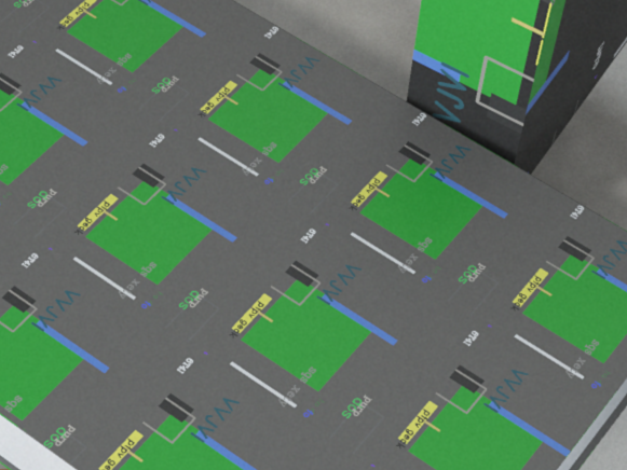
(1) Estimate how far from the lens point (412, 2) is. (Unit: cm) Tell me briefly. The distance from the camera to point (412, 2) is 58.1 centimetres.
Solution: Point (412, 2) sits 58.1 cm from the camera.
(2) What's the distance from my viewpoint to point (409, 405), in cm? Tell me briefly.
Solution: Relative to the camera, point (409, 405) sits at a depth of 45.2 cm.
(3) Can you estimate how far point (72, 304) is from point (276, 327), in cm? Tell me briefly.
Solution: Measured point to point, point (276, 327) and point (72, 304) are 5.4 cm apart.
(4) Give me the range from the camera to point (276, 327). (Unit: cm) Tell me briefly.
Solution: The range from the camera to point (276, 327) is 46.4 cm.
